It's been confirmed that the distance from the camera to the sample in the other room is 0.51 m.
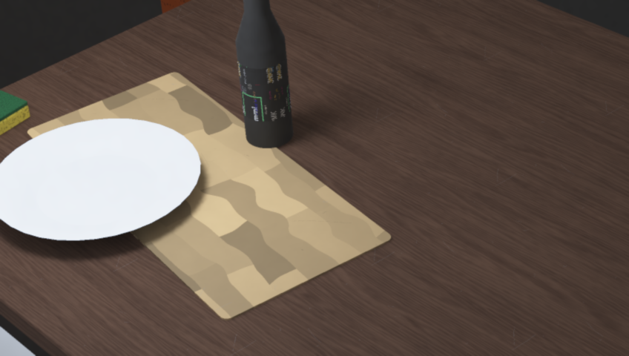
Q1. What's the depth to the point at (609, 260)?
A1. ~1.62 m

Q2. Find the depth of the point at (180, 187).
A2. ~1.76 m

